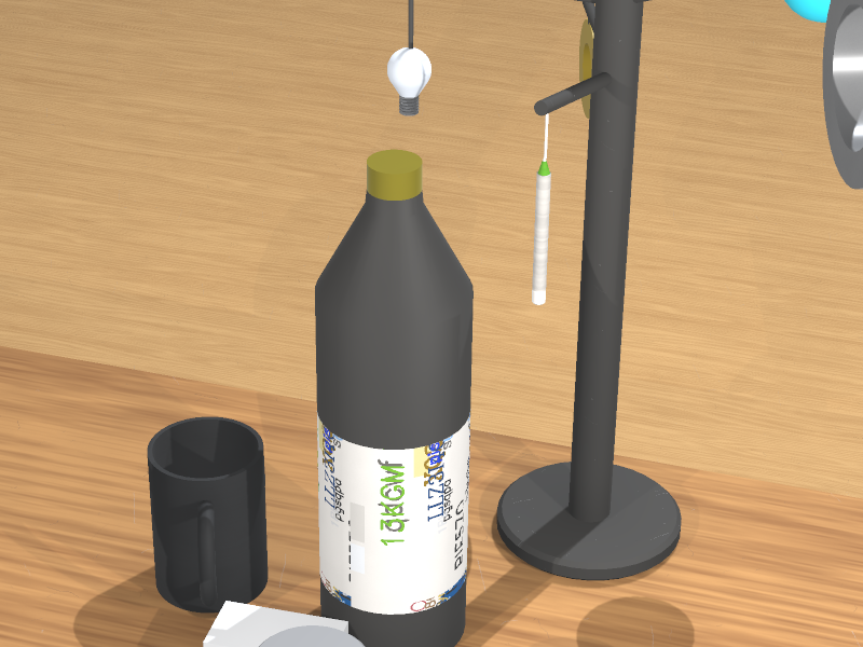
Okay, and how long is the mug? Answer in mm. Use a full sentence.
The longest visible dimension of the mug is 119 millimeters.
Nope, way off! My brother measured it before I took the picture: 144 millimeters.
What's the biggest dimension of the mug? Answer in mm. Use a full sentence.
The overall length of the mug works out to 144 millimeters.
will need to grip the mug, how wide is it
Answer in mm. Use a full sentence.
In reality, the mug is 82 millimeters wide.
